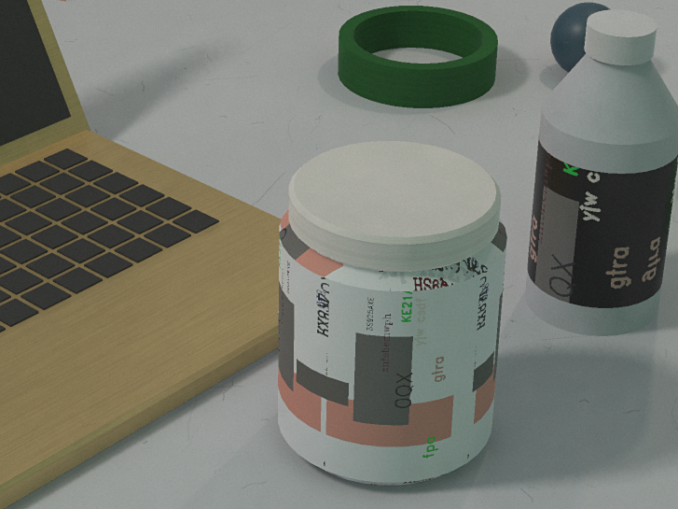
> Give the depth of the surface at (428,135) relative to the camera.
roughly 39 in
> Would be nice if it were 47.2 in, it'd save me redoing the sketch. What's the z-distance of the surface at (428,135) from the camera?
roughly 39 in
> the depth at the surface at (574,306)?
roughly 32.1 in
